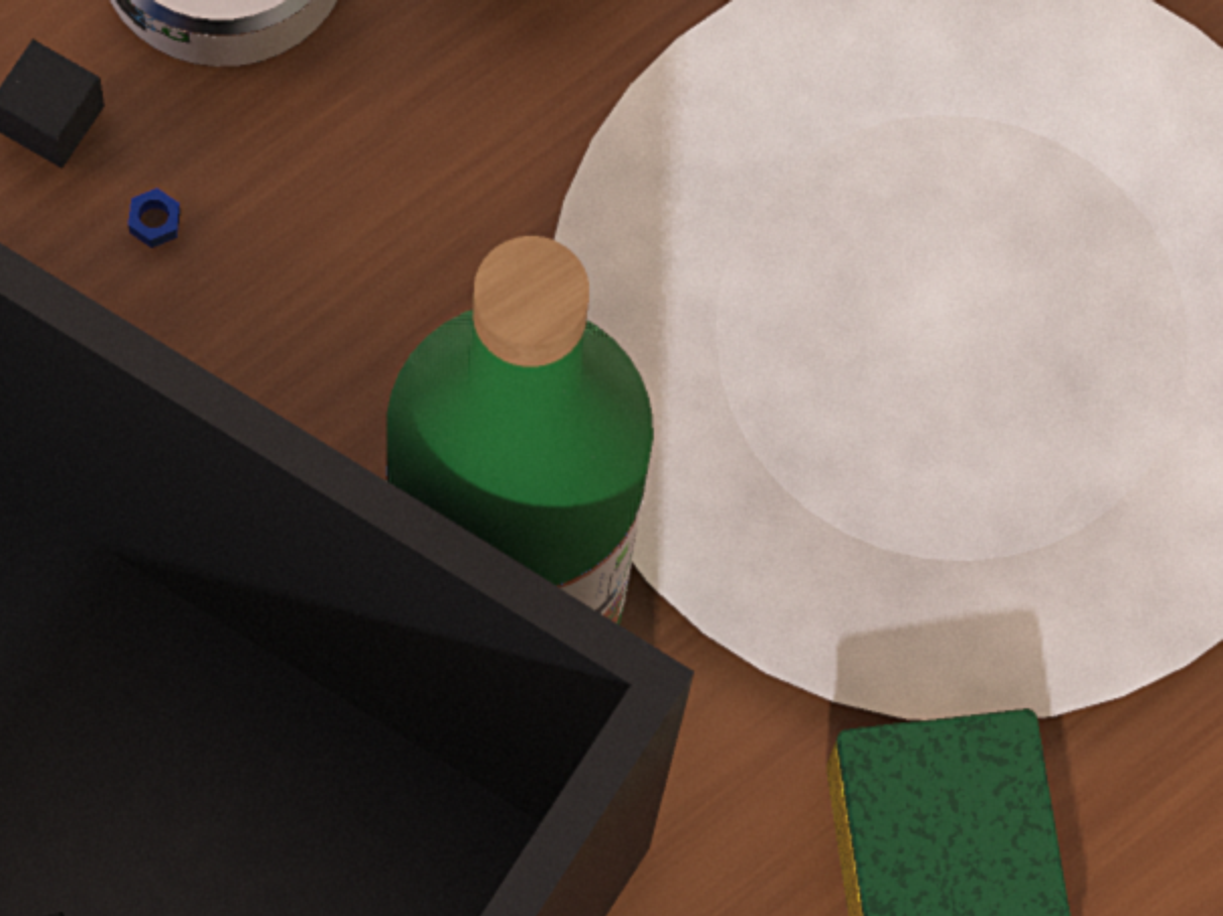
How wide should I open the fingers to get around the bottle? Approx. 7 cm
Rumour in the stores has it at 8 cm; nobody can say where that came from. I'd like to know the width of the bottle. Approx. 7 cm
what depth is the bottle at Approx. 120 cm
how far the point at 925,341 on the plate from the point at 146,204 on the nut Approx. 26 cm
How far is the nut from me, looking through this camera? Approx. 147 cm
